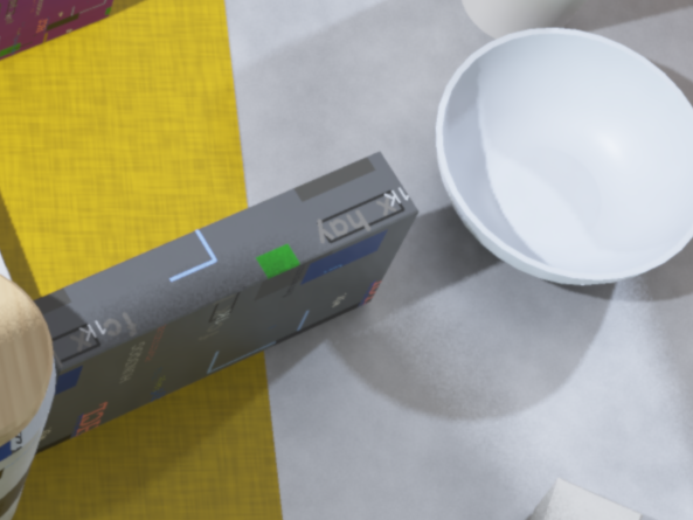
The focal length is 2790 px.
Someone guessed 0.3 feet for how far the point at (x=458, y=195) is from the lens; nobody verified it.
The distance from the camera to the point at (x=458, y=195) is 4.2 feet.
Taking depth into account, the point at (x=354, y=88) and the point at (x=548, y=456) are 0.7 feet apart.
